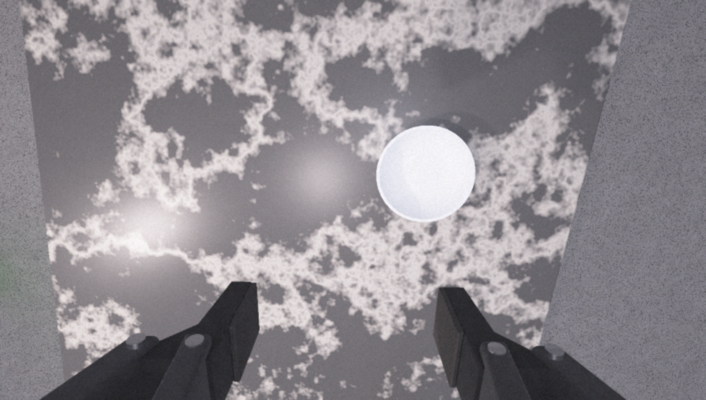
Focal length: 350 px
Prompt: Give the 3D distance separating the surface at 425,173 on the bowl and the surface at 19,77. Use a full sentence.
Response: As the crow flies, the surface at 425,173 on the bowl to the surface at 19,77 is 137.8 centimeters.

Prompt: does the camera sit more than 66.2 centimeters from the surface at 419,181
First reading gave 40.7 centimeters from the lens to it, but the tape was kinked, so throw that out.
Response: nope

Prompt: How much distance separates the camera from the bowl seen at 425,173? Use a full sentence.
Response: Measured from the camera, the bowl seen at 425,173 is 41.8 centimeters away.

